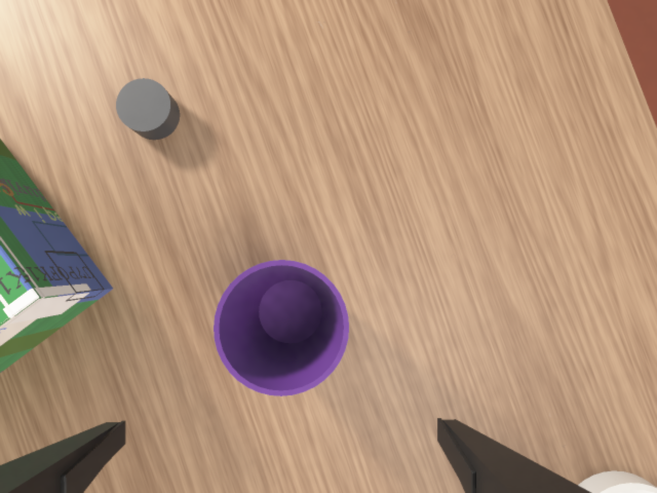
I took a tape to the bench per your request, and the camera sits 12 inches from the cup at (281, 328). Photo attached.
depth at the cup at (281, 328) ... 12 inches
